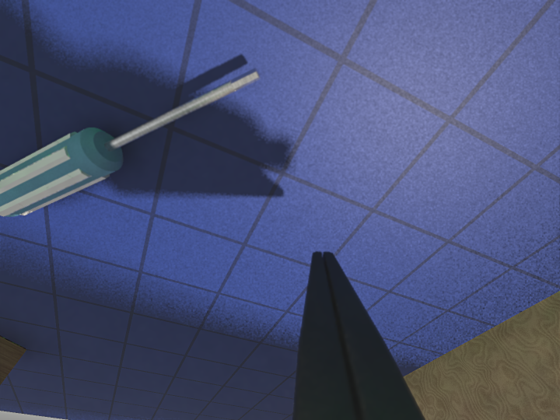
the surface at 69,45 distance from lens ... 97 millimeters
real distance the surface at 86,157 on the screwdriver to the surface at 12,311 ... 193 millimeters
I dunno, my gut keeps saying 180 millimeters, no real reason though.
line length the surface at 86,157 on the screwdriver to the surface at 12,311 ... 193 millimeters
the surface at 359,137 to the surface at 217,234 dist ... 92 millimeters
